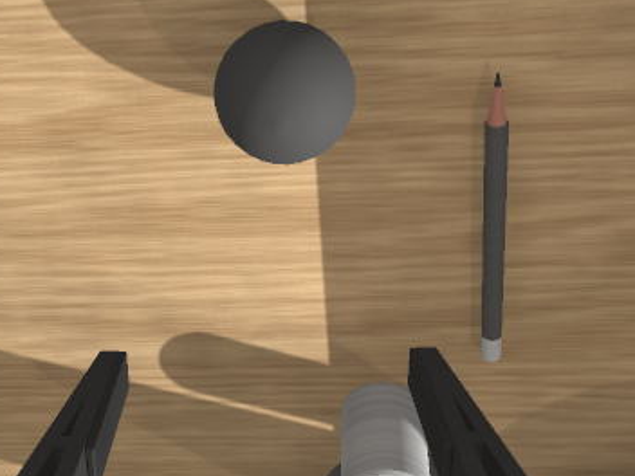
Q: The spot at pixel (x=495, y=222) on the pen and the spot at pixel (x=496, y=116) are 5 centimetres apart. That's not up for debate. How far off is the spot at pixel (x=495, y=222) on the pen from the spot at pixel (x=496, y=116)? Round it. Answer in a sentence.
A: The direct distance between the spot at pixel (x=495, y=222) on the pen and the spot at pixel (x=496, y=116) works out to 5 centimetres.
